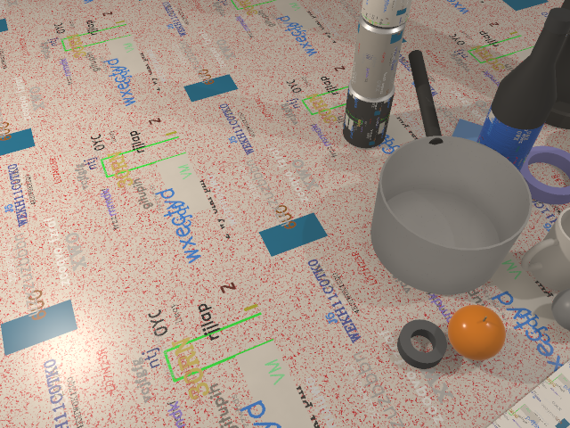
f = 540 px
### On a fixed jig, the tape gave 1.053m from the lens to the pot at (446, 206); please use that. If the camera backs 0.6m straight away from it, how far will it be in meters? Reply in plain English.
Going by the figure you gave, it's 1.653m.

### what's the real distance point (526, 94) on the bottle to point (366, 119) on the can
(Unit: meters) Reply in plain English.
It comes to 0.308m.

